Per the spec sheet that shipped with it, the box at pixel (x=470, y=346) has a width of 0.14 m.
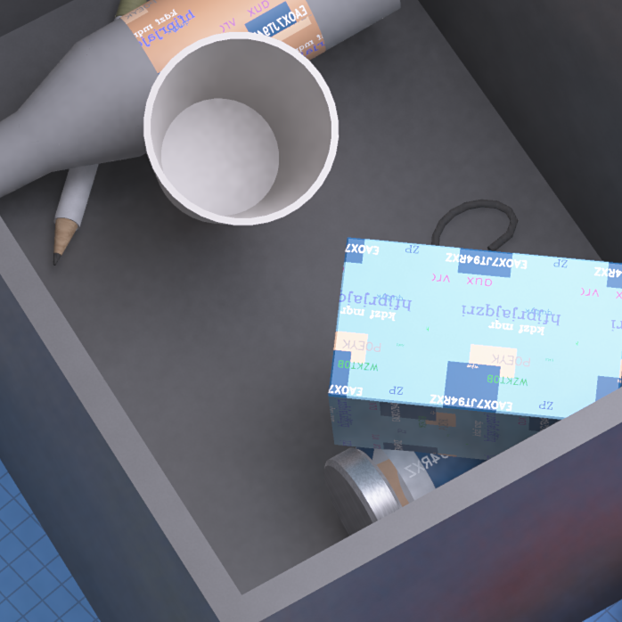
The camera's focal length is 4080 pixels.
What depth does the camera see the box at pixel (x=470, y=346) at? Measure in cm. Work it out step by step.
Physical span = 14.0 cm (as stated)
Edges: (335, 340), (621, 368)
Span in the image = sqrt((621 - 335)^2 + (368 - 340)^2) = 287 px
Depth = focal length * physical span / span in the image = 4080 * 14.0 / 287 = 199.0 cm
